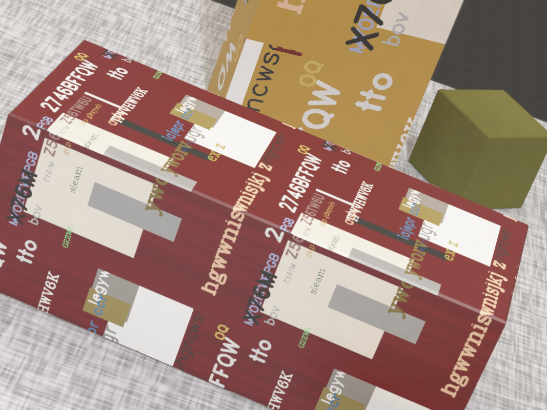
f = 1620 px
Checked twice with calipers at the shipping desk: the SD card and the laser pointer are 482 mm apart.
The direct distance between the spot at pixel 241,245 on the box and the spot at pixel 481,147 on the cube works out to 221 mm.
